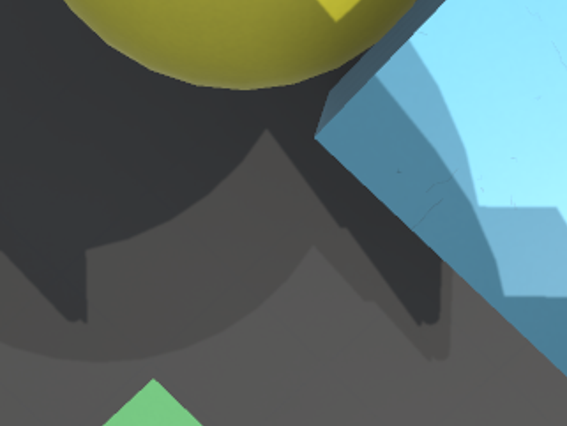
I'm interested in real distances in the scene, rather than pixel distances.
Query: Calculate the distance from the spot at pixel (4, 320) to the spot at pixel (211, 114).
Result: 5 centimeters
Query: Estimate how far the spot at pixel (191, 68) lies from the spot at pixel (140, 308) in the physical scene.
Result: 6.2 centimeters
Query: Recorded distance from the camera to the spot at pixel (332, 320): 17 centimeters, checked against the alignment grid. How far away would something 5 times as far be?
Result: 85 centimeters
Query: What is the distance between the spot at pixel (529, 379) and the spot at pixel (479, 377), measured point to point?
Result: 0.9 centimeters
